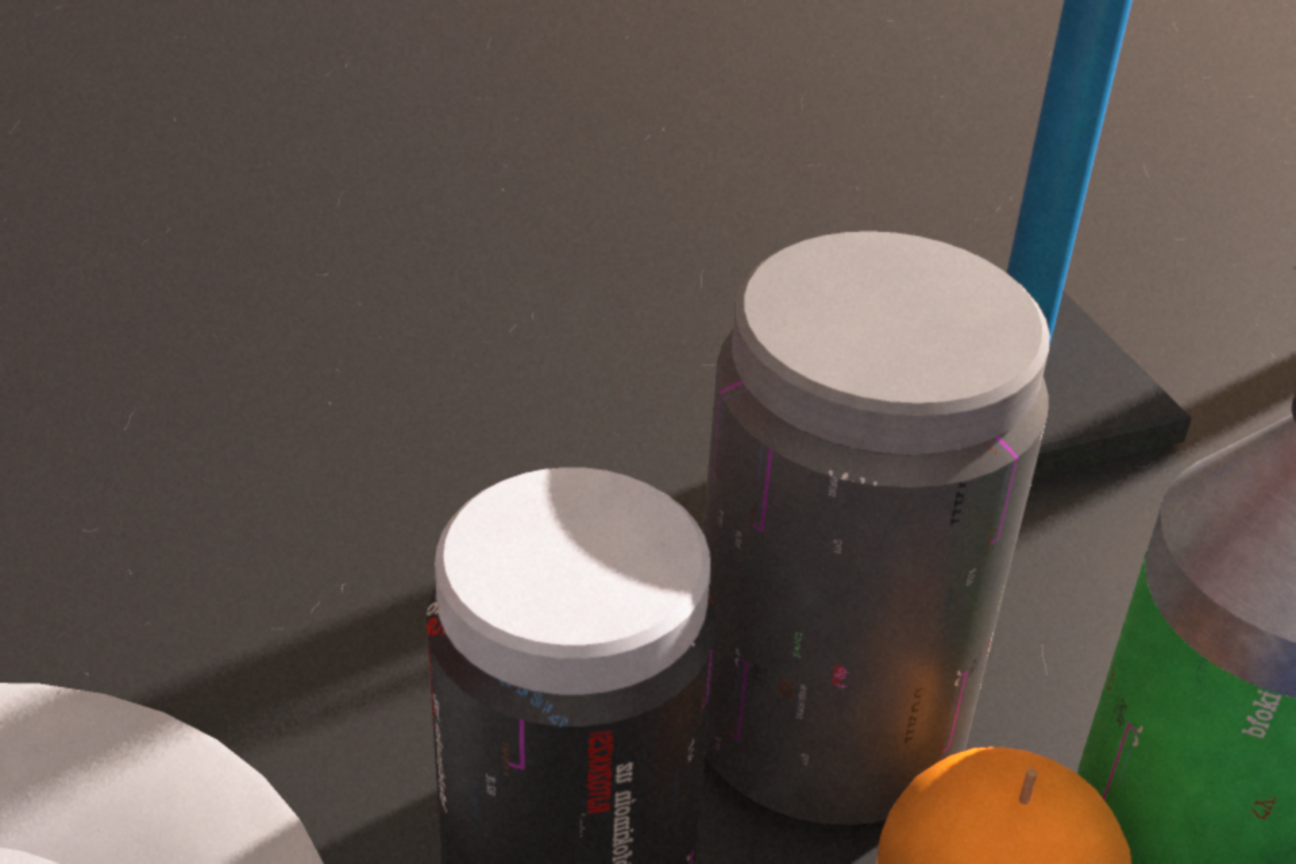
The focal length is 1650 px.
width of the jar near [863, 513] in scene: 7.7 cm
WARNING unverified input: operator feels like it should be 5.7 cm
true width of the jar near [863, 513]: 7.7 cm
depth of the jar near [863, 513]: 37.6 cm
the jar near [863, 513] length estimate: 15.8 cm
